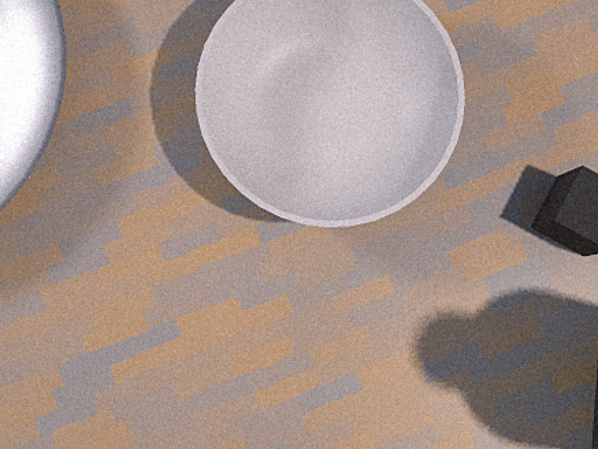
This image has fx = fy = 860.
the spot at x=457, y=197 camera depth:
44.1 cm
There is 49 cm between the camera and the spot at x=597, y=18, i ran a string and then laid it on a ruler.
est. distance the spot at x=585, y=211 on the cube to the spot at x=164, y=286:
21.4 cm
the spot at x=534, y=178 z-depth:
47.6 cm
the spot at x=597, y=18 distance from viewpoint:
49 cm
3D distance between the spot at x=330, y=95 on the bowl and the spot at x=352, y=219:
7.7 cm
